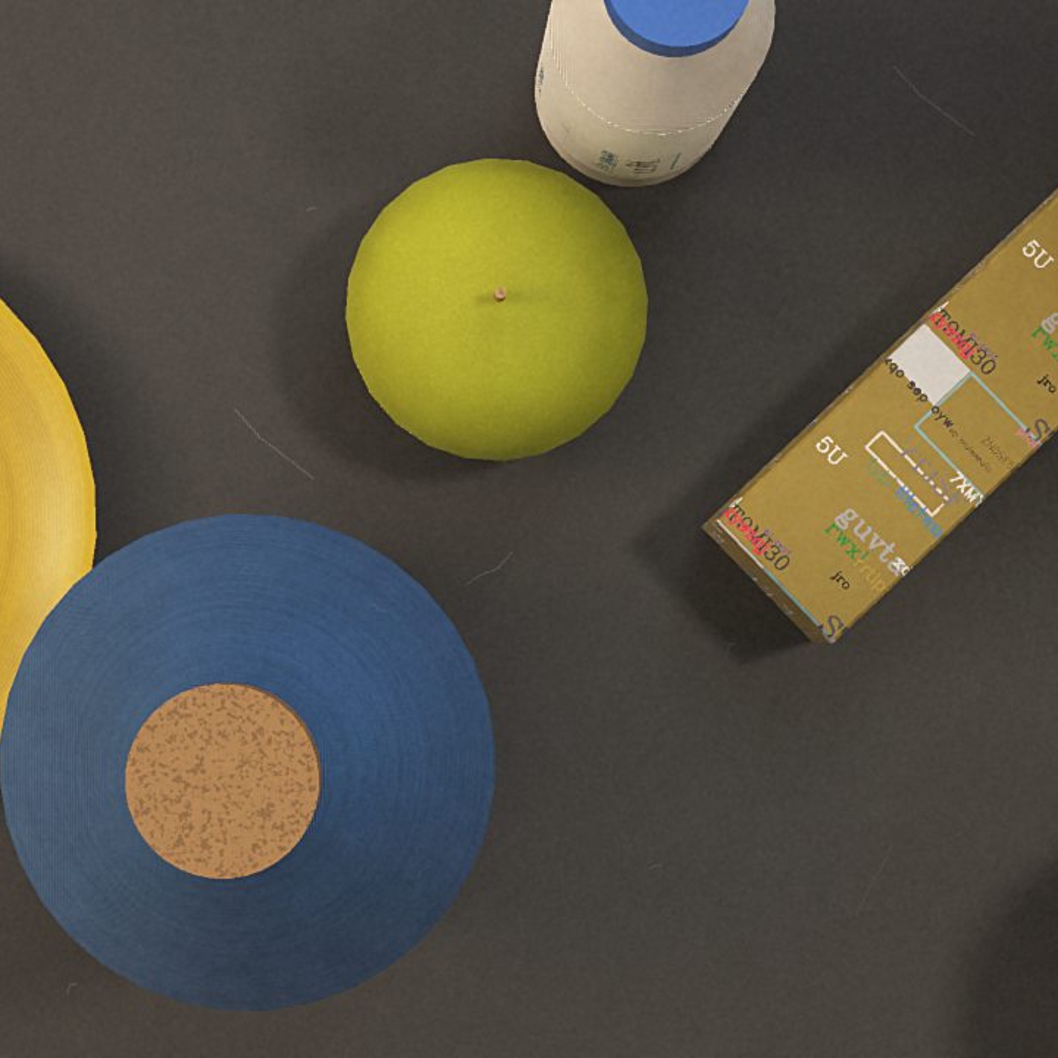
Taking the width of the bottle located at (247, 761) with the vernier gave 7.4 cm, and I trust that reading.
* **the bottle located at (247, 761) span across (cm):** 7.4
